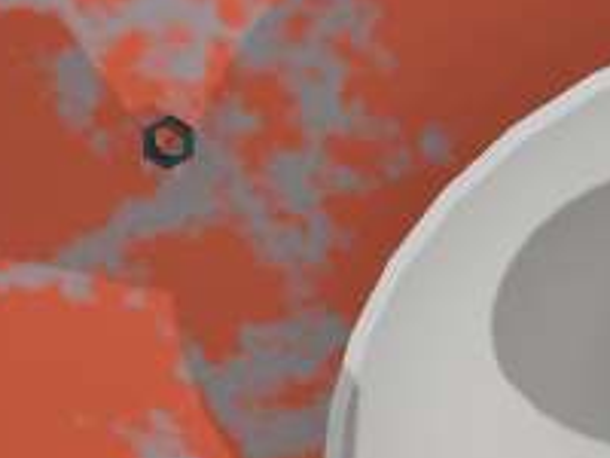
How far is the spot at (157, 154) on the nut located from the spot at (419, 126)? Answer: Measured in 3D, the distance from the spot at (157, 154) on the nut to the spot at (419, 126) is 56 mm.
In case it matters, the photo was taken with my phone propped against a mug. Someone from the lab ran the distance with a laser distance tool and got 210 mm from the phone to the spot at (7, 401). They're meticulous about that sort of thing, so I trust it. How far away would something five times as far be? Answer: That would be 1050 mm.
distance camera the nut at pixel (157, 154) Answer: The nut at pixel (157, 154) has a depth from the camera of 186 mm.
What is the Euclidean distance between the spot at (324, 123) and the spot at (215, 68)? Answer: Measured in 3D, the distance from the spot at (324, 123) to the spot at (215, 68) is 25 mm.
